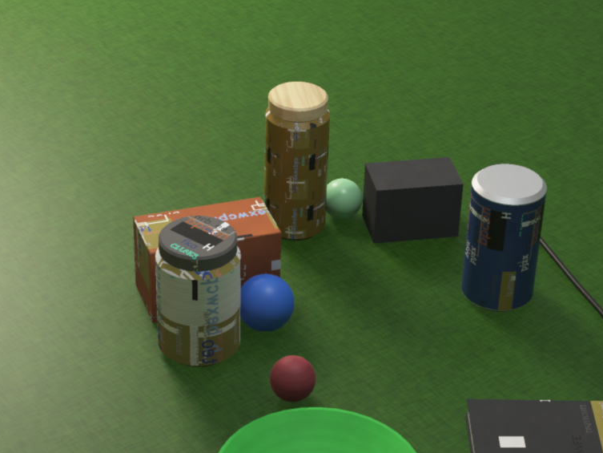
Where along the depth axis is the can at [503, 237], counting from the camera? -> 4.6 ft.
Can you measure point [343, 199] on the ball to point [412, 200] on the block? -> 0.2 ft.
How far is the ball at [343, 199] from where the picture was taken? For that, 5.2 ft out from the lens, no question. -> 5.2 ft.
